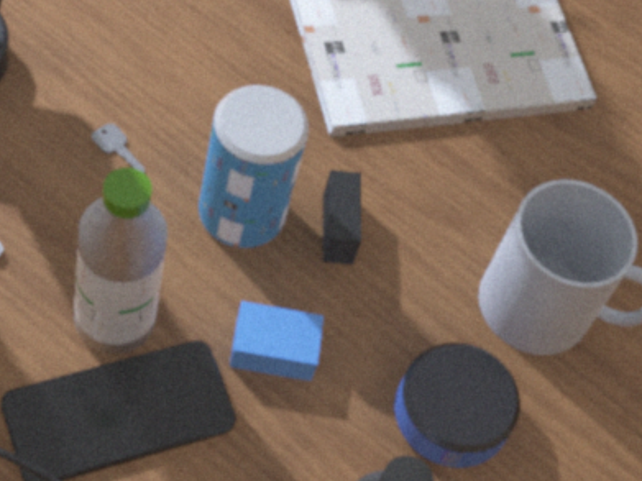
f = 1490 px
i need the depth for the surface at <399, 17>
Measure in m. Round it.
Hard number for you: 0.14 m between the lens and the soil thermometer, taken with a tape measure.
roughly 1.24 m
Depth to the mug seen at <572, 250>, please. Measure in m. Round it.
roughly 1.13 m
